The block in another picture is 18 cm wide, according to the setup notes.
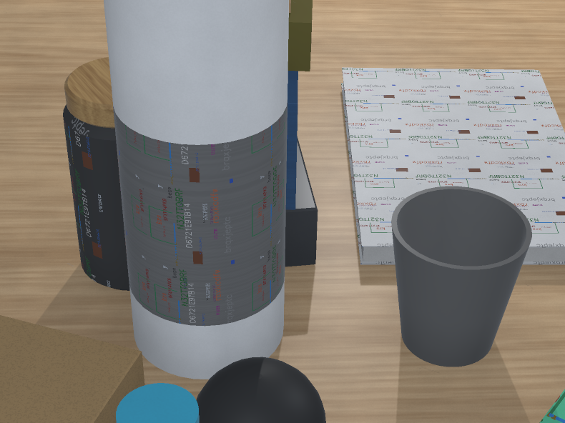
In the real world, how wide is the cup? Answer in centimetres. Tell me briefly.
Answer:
Something like 6.7 cm.
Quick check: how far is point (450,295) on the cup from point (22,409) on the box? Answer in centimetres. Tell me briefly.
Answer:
Roughly 22.7 cm.
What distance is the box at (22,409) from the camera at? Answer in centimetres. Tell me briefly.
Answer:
Close to 54.3 cm.
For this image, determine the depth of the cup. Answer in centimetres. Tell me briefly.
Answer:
It's 58.9 cm away.
